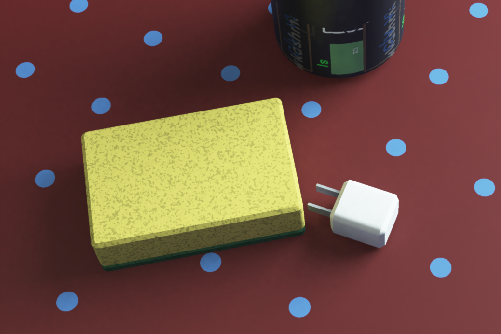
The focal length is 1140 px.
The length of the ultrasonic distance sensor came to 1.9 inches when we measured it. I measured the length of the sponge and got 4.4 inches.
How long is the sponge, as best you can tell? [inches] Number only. 4.4
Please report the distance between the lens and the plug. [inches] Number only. 24.1
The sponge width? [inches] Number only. 3.1
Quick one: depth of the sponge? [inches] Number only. 24.1
